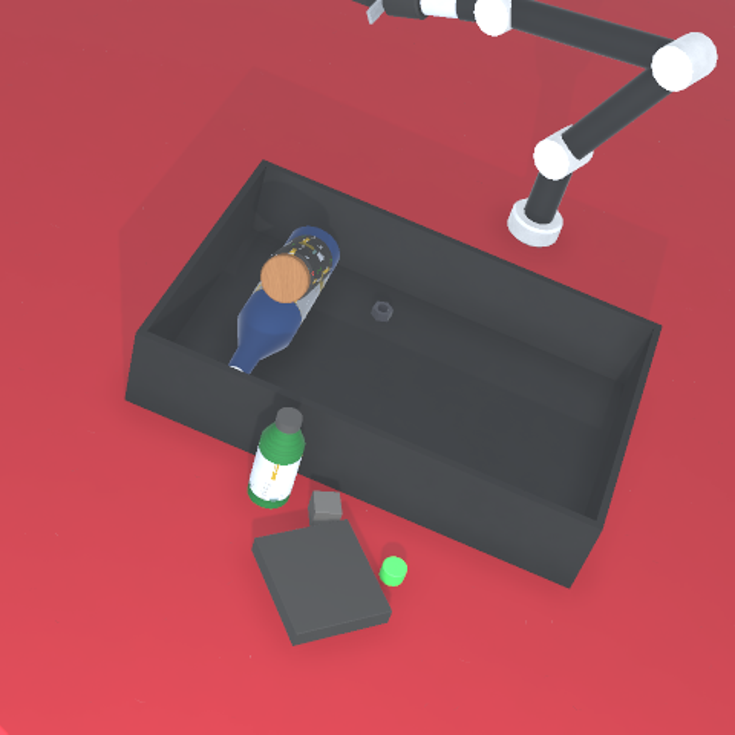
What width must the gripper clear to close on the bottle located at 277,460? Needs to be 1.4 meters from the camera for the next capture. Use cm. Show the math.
Distance ~ 168.0 cm
Edges: (258, 452), (299, 463)
Size in the image = sqrt((299 - 258)**2 + (463 - 452)**2) = 42 px
Focal length ~ 1440 px
Physical size = distance * size in the image / focal length = 168.0 * 42 / 1440 = 4.9 cm
